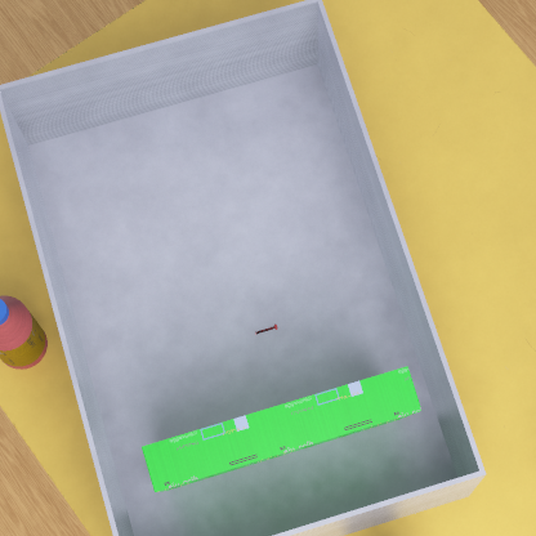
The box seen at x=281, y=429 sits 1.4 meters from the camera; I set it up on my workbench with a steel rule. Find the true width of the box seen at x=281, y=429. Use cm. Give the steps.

Depth = 140.0 cm (from the question)
Edge pixels: (274, 406), (288, 453)
Span in pixels = √((288 - 274)² + (453 - 406)²) = 49 px
Focal length ≈ 1340 px
Physical span = depth · span in pixels / focal length = 140.0 · 49 / 1340 = 5.1 cm
